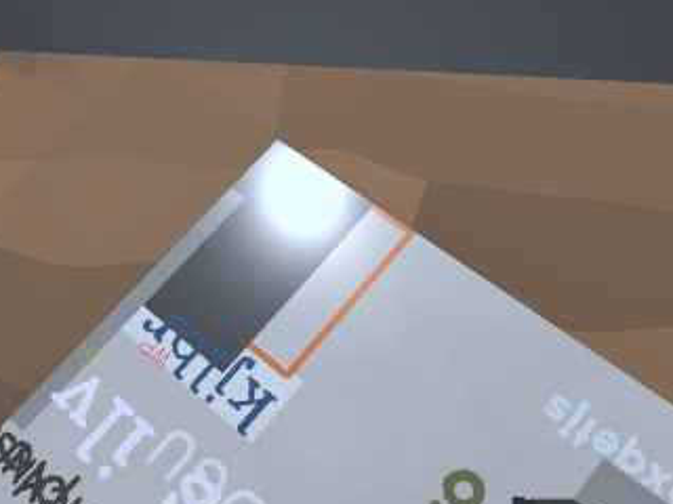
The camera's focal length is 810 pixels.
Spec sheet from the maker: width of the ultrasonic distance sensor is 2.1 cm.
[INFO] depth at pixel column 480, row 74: 23.9 cm
